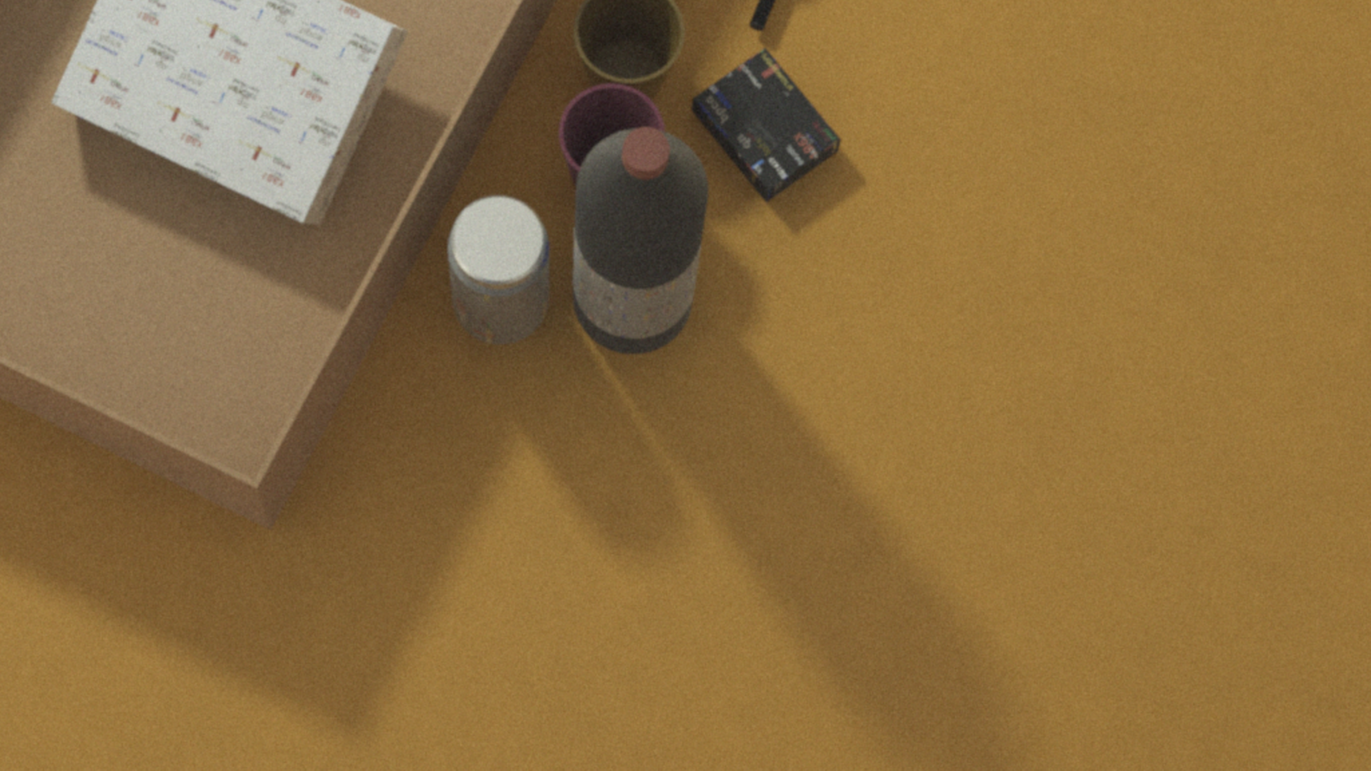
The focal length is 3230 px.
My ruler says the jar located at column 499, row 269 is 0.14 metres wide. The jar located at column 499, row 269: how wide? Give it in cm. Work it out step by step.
Real size ≈ 14.0 cm, as given
There's nothing to calculate: the width is 14.0 cm.
